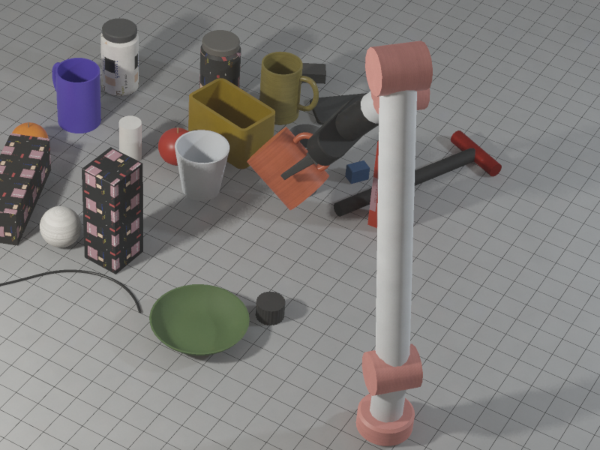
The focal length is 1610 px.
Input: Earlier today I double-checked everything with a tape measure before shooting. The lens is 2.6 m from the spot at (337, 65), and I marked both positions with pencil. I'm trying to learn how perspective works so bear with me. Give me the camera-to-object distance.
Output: 2.6 m
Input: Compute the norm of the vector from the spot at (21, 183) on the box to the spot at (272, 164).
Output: Roughly 0.35 m
